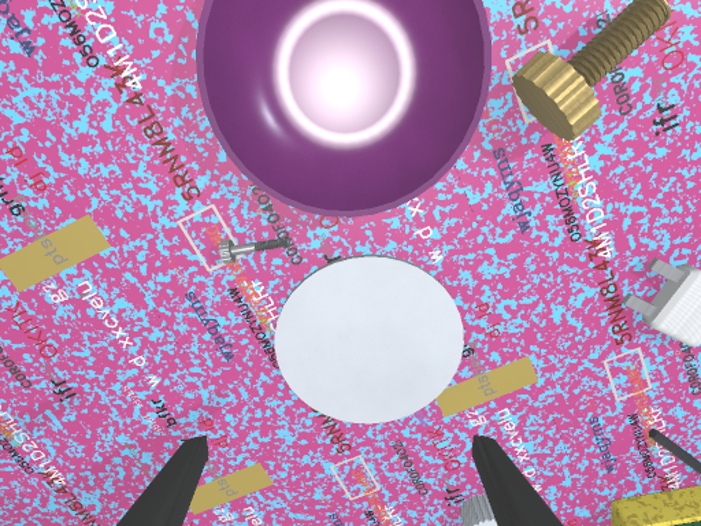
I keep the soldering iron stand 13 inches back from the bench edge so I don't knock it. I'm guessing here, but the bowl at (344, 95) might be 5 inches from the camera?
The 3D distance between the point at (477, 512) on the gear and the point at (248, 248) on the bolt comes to 8 inches.
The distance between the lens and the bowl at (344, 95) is 8 inches.
